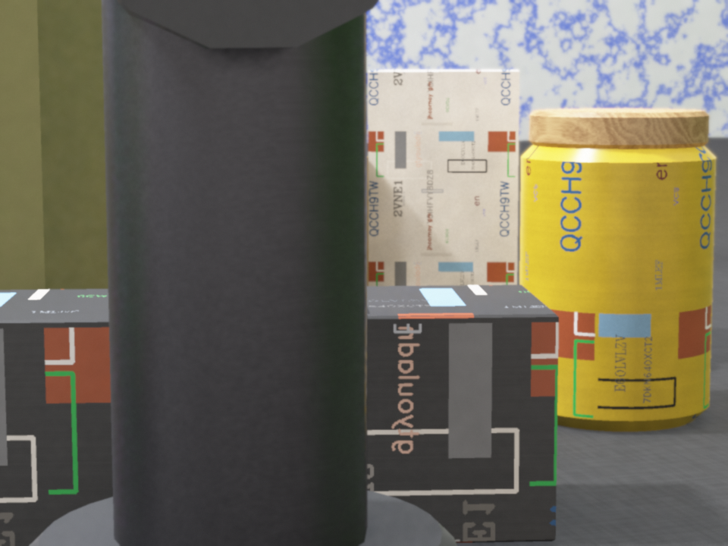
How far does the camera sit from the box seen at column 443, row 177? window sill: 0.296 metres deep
0.771 metres
